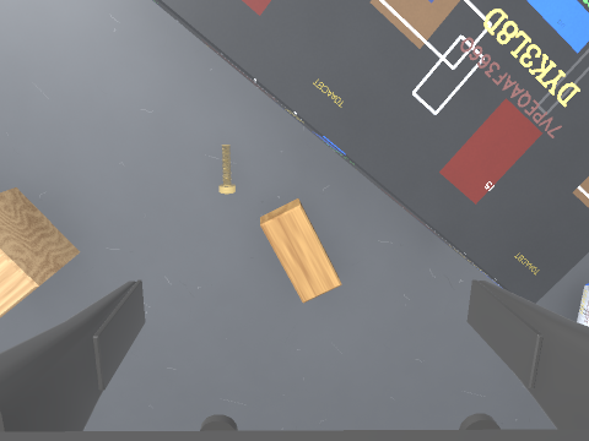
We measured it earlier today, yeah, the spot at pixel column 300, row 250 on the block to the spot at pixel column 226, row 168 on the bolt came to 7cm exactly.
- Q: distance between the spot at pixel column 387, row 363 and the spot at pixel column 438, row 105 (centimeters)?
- 21cm.
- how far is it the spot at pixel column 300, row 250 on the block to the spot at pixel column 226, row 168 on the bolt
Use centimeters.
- 7cm.
